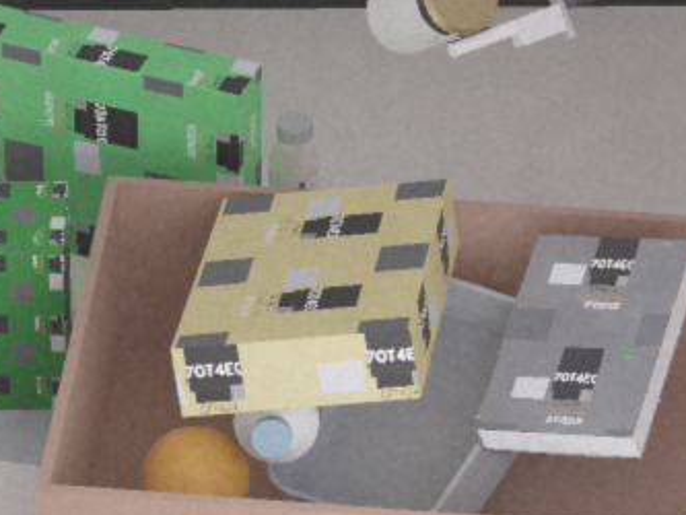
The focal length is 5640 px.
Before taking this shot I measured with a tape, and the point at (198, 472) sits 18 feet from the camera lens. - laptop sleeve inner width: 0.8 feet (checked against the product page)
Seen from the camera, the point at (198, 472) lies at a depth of 18 feet.
